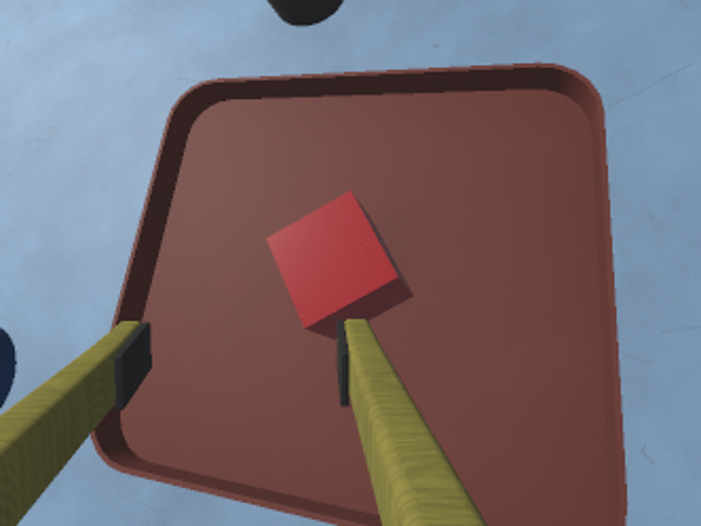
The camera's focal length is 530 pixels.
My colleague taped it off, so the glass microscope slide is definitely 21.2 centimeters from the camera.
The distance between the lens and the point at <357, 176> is 27.5 centimeters.
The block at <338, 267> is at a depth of 22.1 centimeters.
